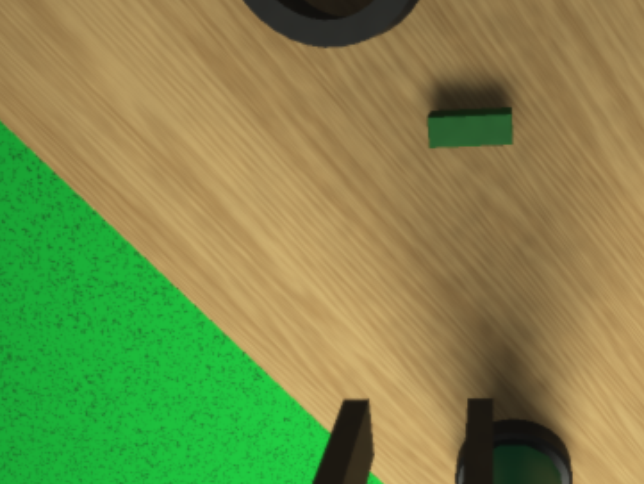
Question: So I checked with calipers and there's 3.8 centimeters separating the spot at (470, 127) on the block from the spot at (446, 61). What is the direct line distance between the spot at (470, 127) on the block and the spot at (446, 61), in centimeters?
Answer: 3.8 centimeters

